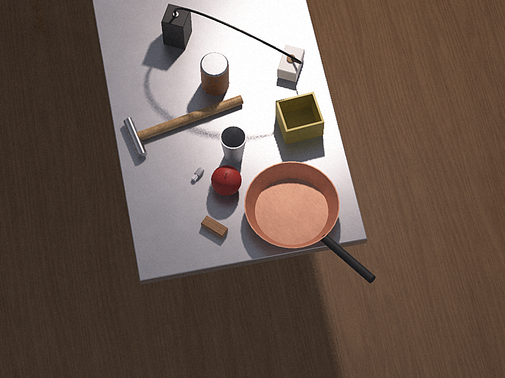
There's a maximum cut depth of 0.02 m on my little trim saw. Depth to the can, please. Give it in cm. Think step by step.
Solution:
Real span ≈ 7.1 cm
Edge pixels: (201, 74), (228, 73)
Span in the image = sqrt((228 - 201)^2 + (74 - 73)^2) = 27 px
Focal length ≈ 1410 px
Depth = focal length * real span / span in the image = 1410 * 7.1 / 27 = 370.8 cm
